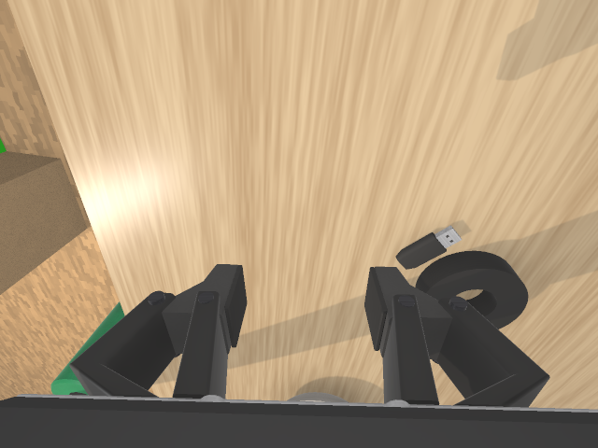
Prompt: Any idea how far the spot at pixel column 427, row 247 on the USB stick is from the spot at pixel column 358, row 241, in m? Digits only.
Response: 0.047

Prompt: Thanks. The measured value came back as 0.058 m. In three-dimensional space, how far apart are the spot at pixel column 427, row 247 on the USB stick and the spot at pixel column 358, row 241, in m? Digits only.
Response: 0.058

